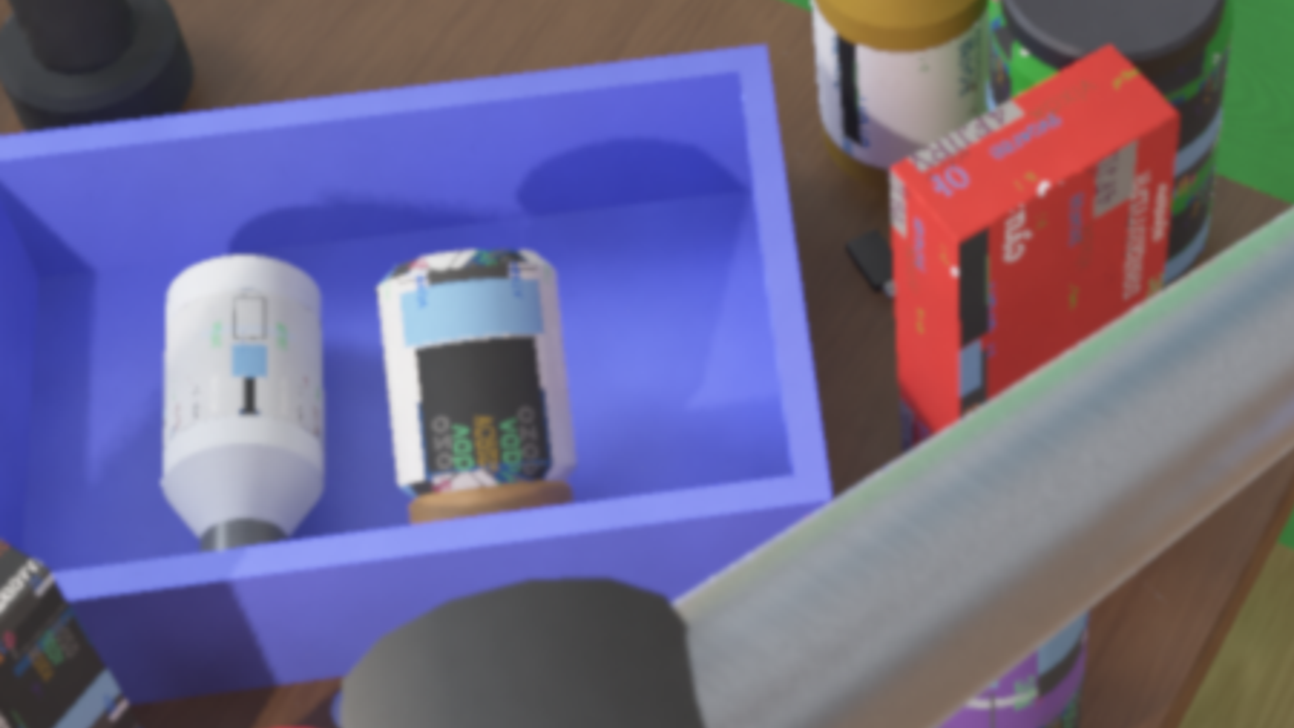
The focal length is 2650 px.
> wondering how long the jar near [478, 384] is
9 centimeters.
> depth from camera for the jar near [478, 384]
Looks like 89.5 centimeters.
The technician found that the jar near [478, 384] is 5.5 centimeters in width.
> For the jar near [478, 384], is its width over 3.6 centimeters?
Yep
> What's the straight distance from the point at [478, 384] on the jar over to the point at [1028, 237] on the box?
18.2 centimeters
